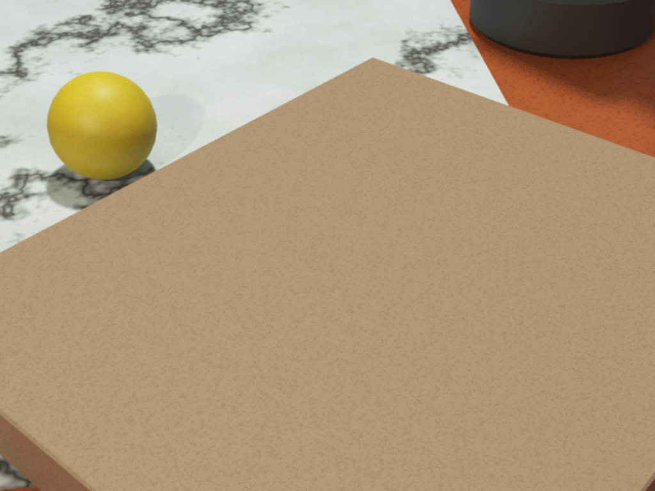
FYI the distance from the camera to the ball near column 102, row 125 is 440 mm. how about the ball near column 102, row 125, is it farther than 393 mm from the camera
yes
